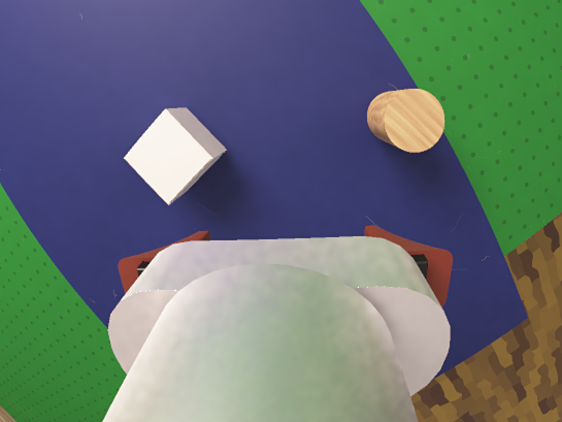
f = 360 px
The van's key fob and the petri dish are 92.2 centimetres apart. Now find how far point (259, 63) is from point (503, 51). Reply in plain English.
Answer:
The distance is about 18.7 centimetres.
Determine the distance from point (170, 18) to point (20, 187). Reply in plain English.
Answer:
That's roughly 20.5 centimetres.
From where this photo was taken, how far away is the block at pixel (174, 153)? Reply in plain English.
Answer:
About 21.3 centimetres.
